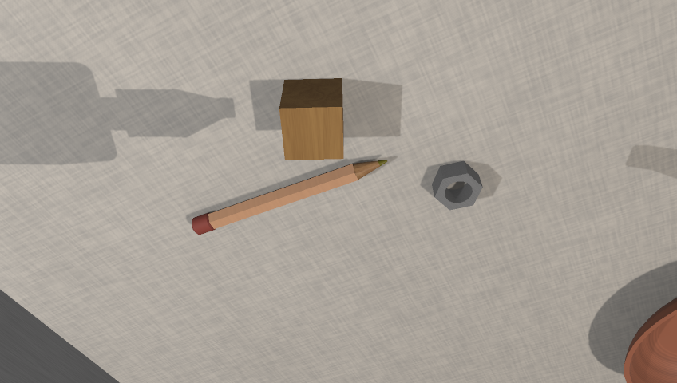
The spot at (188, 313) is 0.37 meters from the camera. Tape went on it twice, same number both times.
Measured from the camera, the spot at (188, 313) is 0.37 meters away.
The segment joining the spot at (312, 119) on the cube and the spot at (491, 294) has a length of 0.19 meters.
